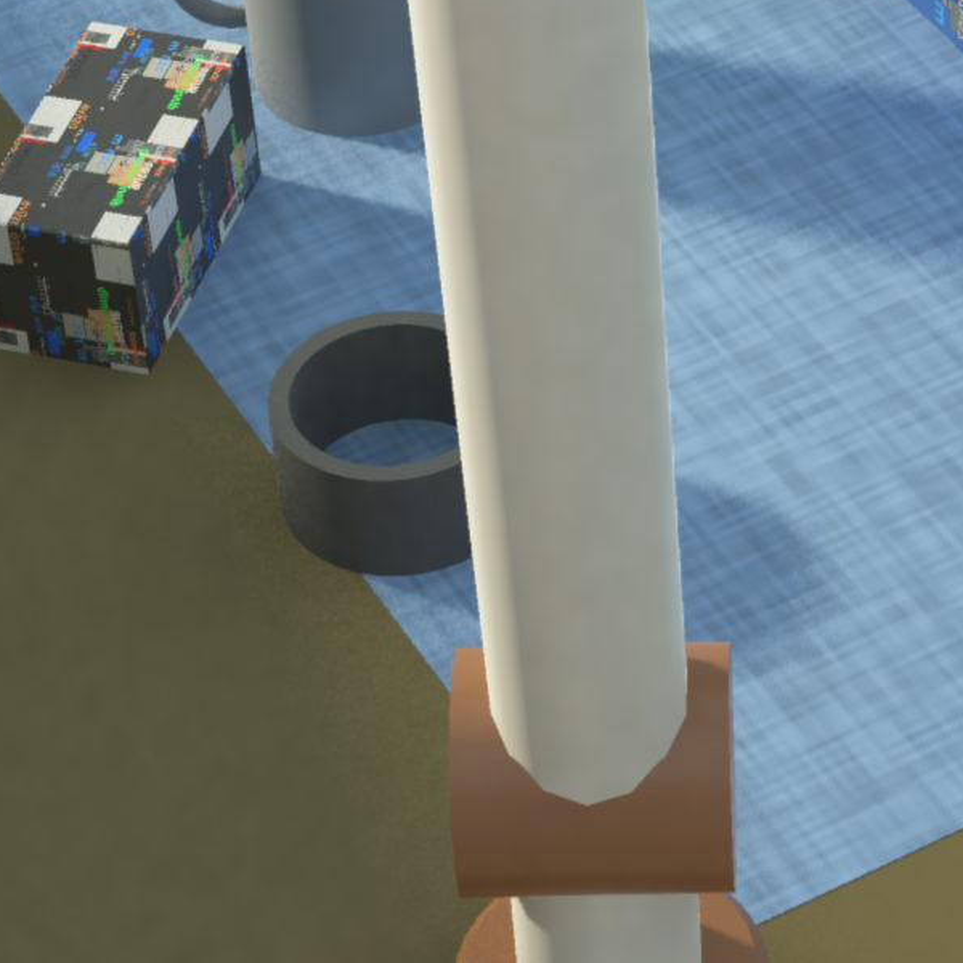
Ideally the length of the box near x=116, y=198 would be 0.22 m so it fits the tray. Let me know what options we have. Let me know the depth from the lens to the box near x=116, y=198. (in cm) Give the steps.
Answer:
Physical size ≈ 14.2 cm
Opposite edges: (27, 352), (202, 39)
Size in the image = √((202 − 27)² + (352 − 39)²) = 359 px
Focal length ≈ 4450 px
Distance from the camera = focal length × physical size ÷ size in the image = 4450 × 14.2 ÷ 359 = 176.0 cm
